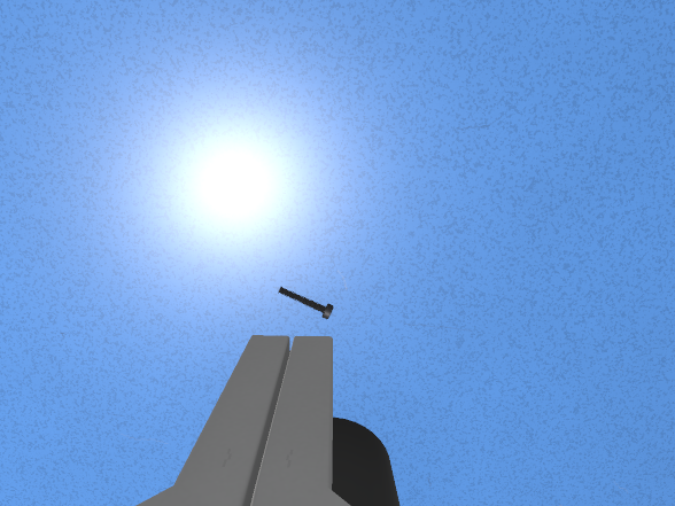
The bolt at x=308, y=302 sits 20.7 centimetres from the camera.
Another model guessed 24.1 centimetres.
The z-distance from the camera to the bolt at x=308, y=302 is 20.7 centimetres.
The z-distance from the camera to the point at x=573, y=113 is 18.3 centimetres.
